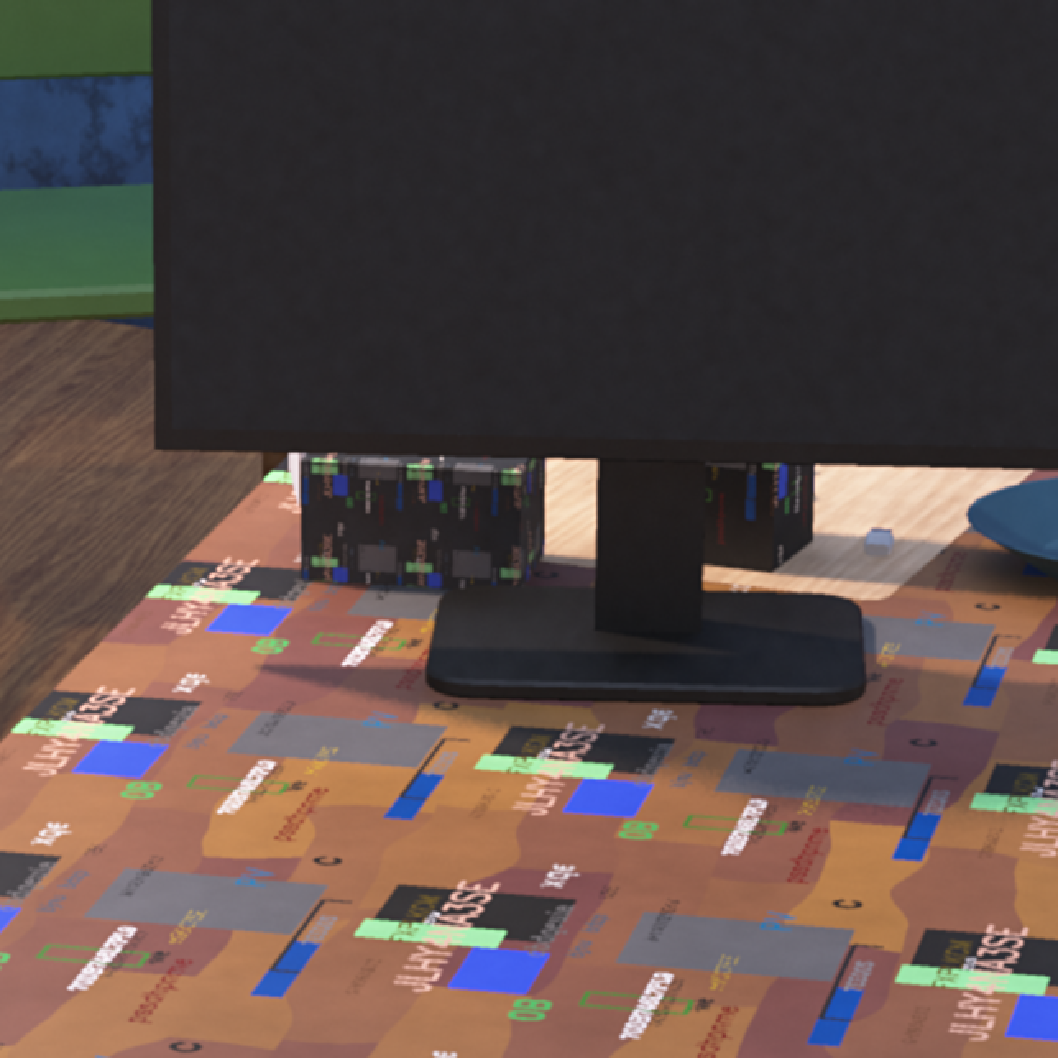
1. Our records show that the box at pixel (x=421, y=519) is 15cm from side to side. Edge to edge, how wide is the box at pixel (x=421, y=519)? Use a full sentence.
Width-wise, the box at pixel (x=421, y=519) comes in at 15cm.
